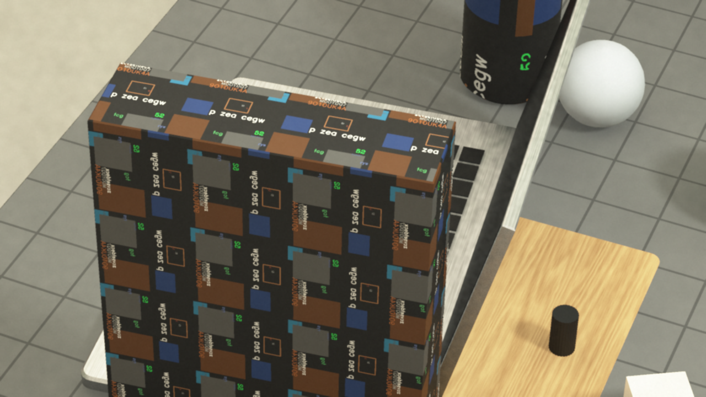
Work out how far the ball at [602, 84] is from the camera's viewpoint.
1.6 metres

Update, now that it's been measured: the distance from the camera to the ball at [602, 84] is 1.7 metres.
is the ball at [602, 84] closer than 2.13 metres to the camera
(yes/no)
Yes

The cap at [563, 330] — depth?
1.53 metres

